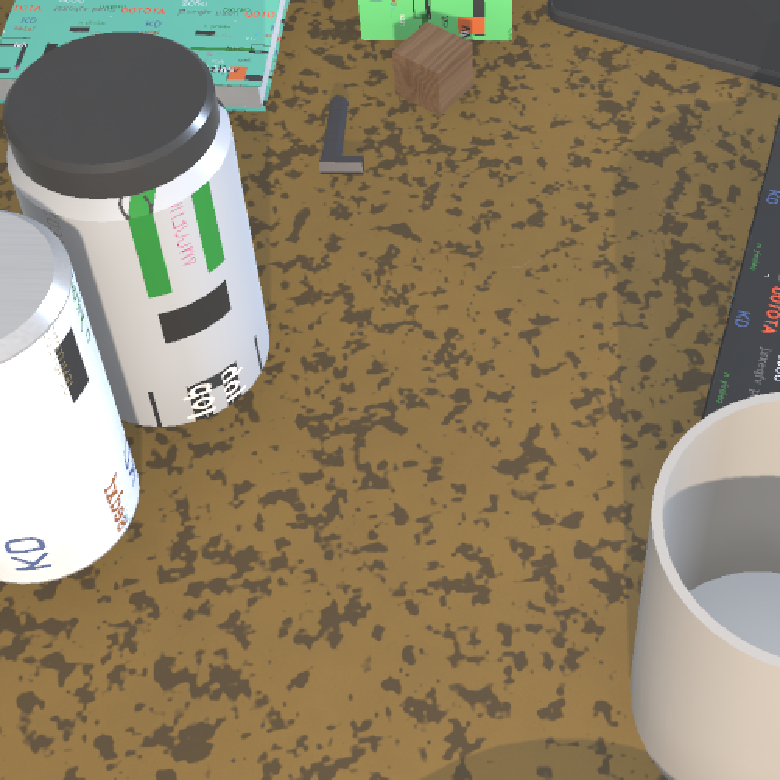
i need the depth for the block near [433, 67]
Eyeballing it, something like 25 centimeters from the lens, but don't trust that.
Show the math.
Actual size ≈ 3.8 cm
Endpoints: (396, 49), (471, 87)
Size in pixels = √((471 - 396)² + (87 - 49)²) = 84 px
Focal length ≈ 1550 px
Distance from the camera = focal length × actual size / size in pixels = 1550 × 3.8 / 84 = 70.1 cm
